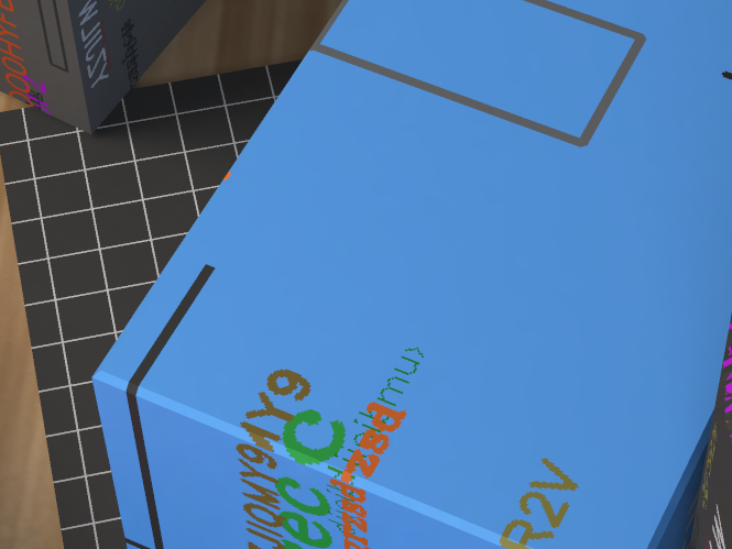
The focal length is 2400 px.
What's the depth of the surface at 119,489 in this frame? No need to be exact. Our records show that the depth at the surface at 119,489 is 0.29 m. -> 0.29 m
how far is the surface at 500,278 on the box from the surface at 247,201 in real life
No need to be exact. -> 0.03 m
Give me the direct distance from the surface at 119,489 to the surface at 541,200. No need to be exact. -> 0.06 m
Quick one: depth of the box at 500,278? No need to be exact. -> 0.28 m
